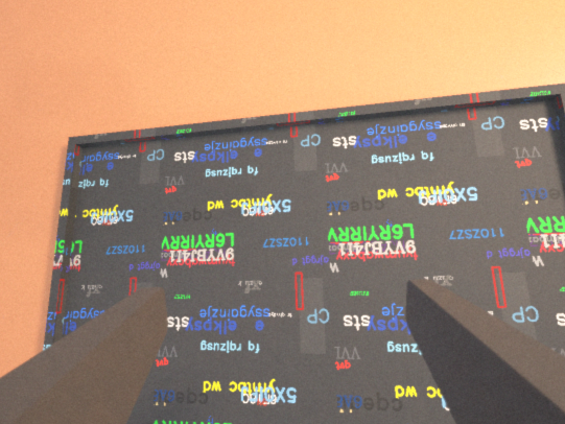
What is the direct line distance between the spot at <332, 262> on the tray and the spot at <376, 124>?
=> 3.5 in
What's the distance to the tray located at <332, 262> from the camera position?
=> 8 in
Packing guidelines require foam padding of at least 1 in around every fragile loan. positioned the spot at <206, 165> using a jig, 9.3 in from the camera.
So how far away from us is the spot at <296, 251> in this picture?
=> 8.4 in
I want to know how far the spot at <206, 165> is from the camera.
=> 9.3 in
